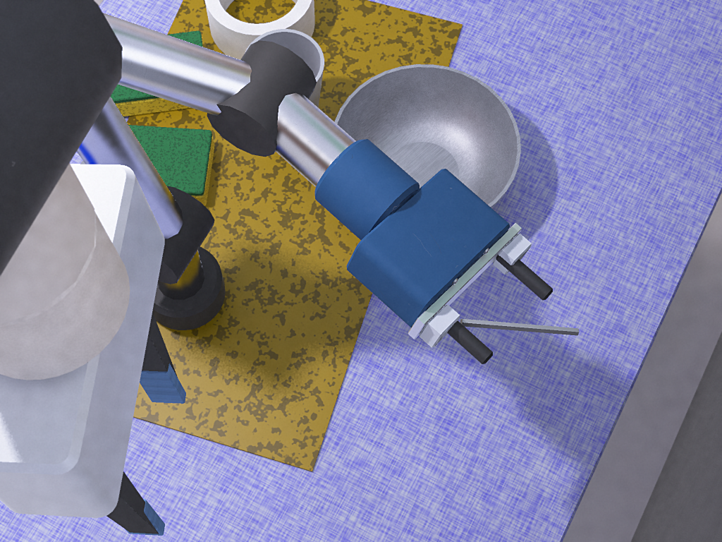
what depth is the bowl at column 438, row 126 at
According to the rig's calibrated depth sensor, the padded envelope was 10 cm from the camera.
110.9 cm
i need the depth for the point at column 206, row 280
101.3 cm
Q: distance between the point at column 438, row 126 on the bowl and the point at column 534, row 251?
14.6 cm
